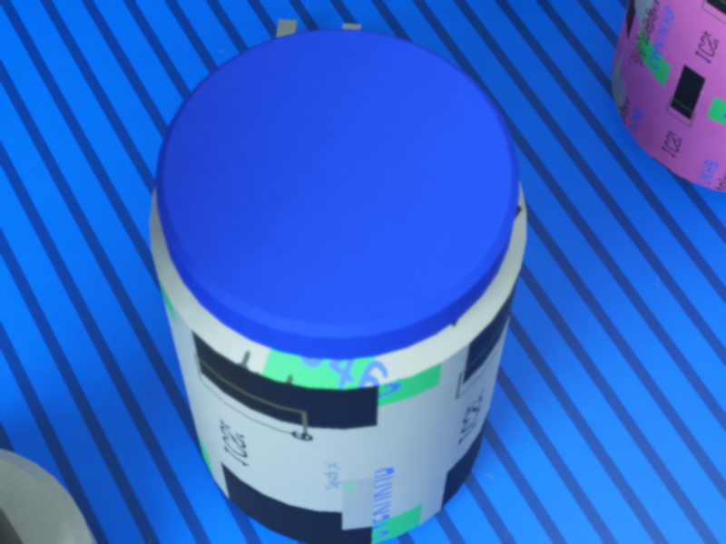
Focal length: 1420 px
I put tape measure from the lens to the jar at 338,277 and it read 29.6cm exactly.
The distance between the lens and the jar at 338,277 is 29.6cm.
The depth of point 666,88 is 43.9cm.
